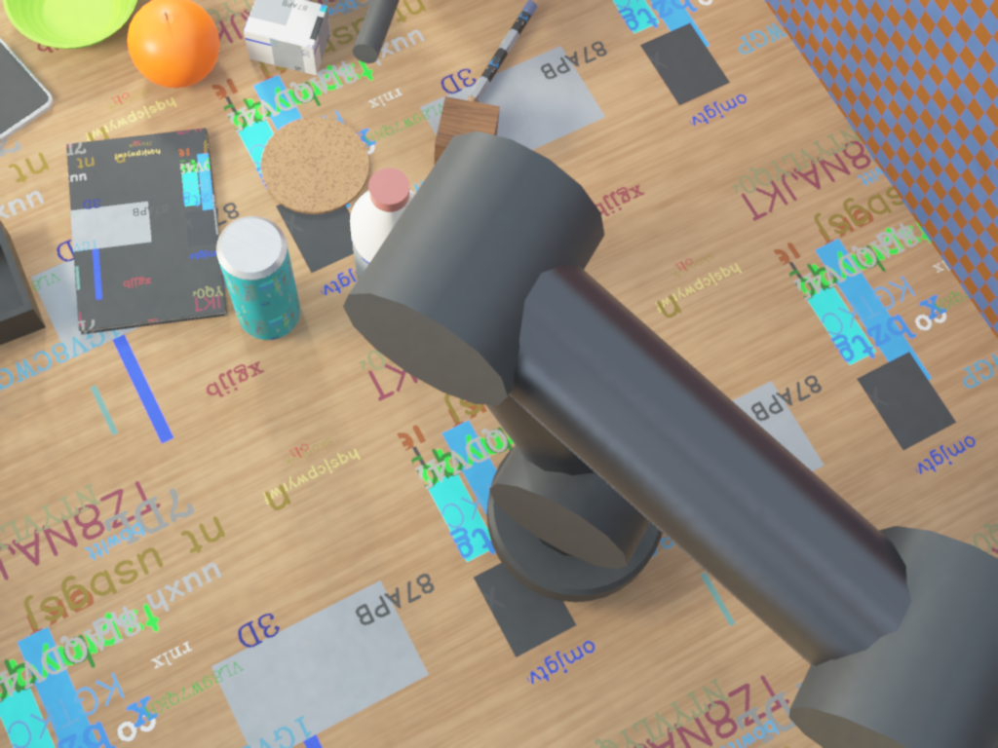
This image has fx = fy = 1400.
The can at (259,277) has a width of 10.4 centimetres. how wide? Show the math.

True span: about 10.4 cm (as stated)
There's nothing to calculate: the width is 10.4 cm.
